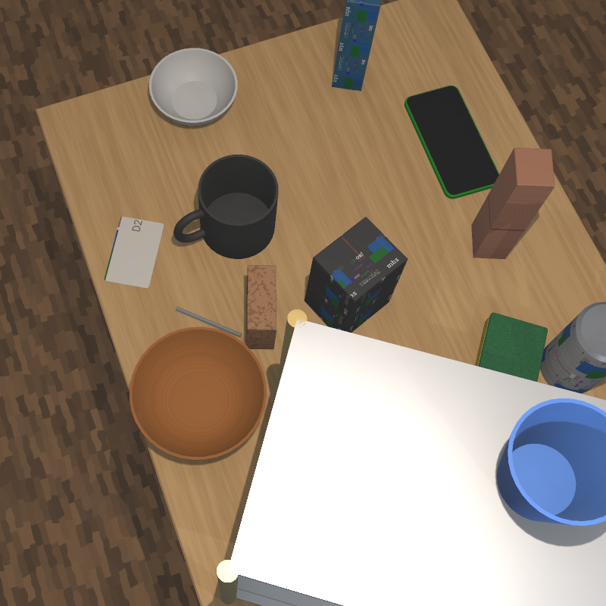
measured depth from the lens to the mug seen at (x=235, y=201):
109.6 cm
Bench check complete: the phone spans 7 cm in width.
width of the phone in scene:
7 cm
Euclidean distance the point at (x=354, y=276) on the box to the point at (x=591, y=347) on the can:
23.2 cm
